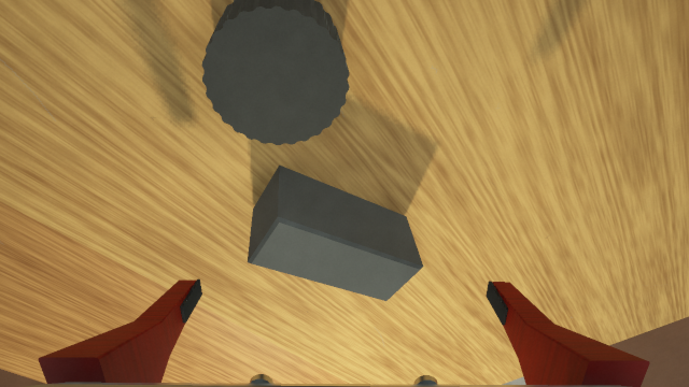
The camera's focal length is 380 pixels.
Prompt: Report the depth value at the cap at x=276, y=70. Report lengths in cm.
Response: 10.2 cm.

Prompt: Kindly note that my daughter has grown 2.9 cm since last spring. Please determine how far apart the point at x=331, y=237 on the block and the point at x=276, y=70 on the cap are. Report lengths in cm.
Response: 6.2 cm.

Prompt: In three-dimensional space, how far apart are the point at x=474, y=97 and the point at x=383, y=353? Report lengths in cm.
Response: 19.5 cm.

